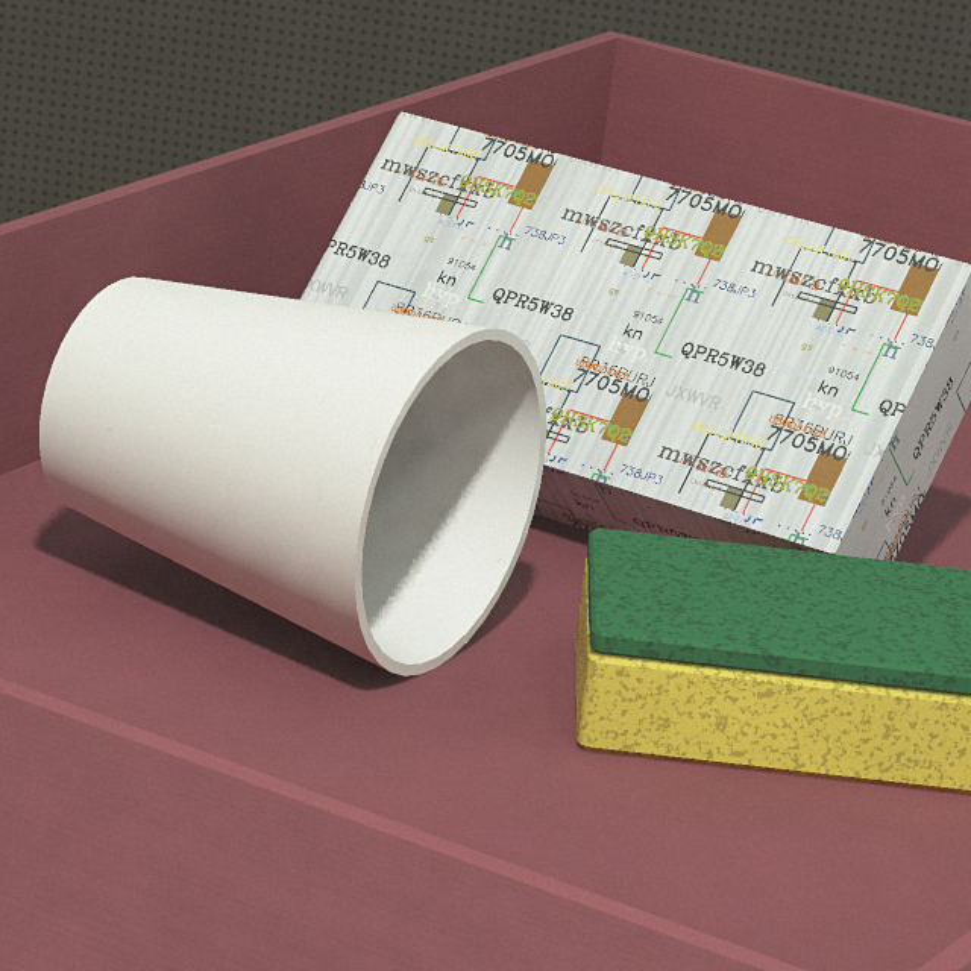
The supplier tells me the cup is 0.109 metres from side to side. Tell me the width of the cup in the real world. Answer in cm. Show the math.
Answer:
True size = 10.9 cm (your figure)
No estimate is needed, so the answer is 10.9 cm.
